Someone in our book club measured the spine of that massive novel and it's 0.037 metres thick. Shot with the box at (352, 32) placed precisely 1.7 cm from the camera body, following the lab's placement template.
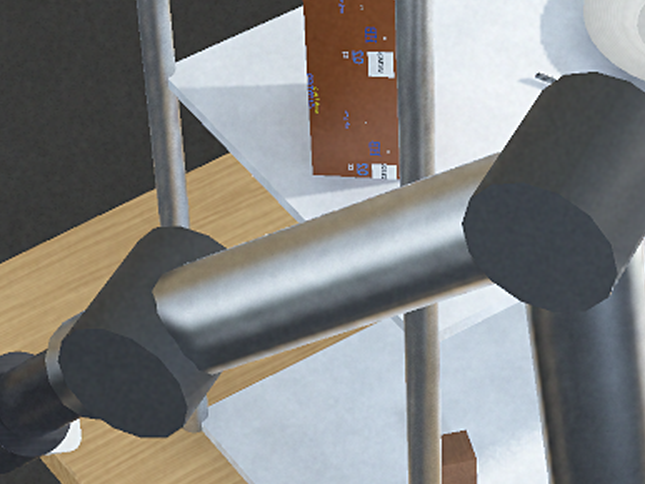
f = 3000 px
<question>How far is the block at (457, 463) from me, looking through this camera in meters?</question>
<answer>2.04 metres</answer>
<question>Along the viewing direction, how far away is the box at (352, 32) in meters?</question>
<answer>Roughly 1.74 metres. The 1.7 cm figure must have the wrong number or unit.</answer>
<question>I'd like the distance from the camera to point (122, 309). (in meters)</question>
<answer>1.52 metres</answer>
